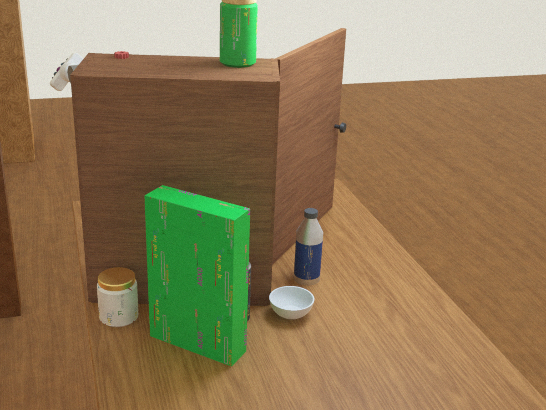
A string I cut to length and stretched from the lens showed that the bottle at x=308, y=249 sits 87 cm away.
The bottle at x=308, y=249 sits 87 cm from the camera.
